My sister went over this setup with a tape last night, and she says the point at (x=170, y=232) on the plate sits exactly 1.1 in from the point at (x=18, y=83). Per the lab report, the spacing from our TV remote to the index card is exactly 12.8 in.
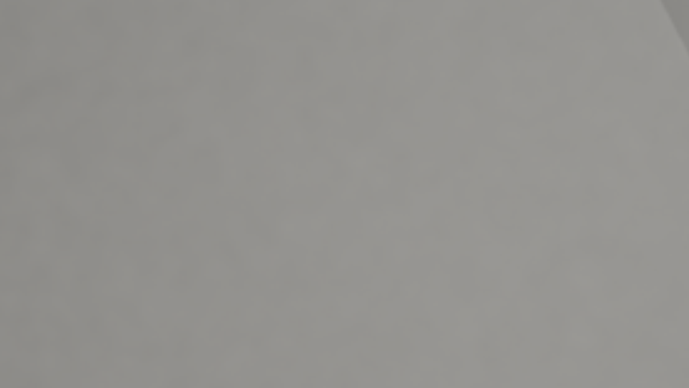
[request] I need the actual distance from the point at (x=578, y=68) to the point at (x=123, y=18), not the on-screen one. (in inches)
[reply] 2.3 in.
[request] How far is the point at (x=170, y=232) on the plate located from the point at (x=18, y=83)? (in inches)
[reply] 1.1 in.
